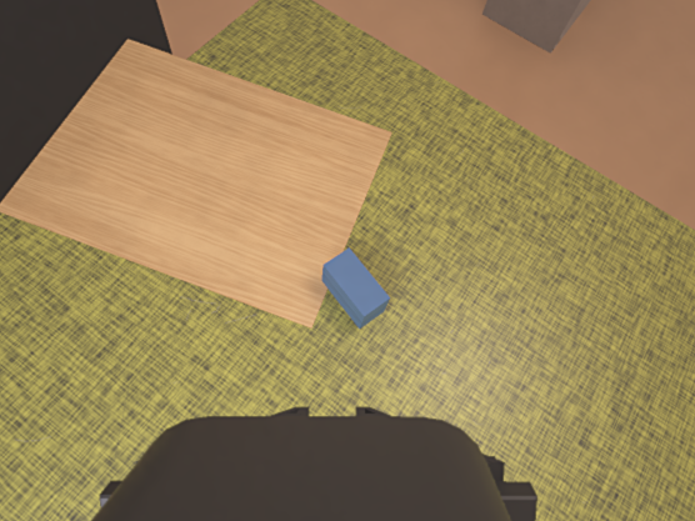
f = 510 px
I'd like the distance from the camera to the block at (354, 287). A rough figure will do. approximately 37 cm
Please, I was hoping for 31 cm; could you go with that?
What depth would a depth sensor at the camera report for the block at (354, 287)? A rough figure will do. approximately 37 cm
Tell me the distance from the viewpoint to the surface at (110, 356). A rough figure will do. approximately 37 cm
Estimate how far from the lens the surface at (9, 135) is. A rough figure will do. approximately 67 cm
